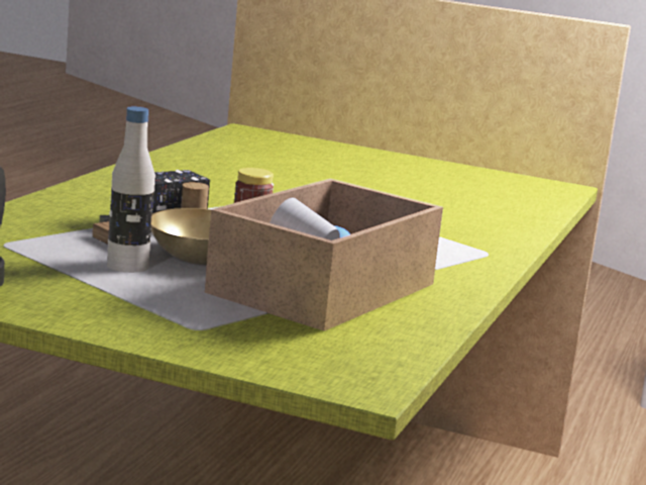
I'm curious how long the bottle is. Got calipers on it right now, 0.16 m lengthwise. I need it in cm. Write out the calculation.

Physical span = 16.0 cm (given)
Answer: 16.0 cm
